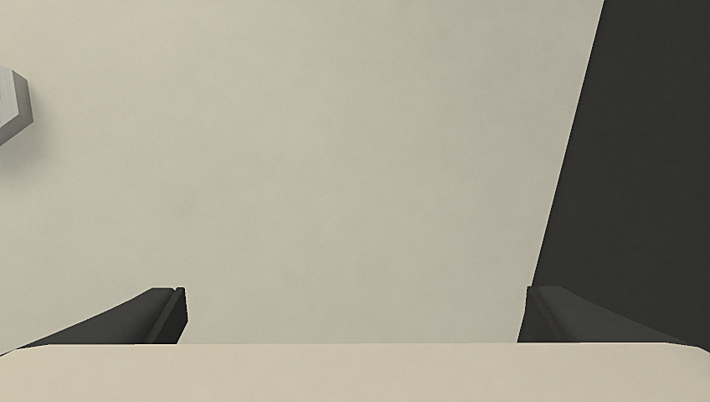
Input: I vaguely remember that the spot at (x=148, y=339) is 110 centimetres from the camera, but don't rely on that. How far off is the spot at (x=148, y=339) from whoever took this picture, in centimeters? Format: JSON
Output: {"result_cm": 12}
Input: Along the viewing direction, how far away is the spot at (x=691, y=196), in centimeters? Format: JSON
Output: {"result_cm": 32}
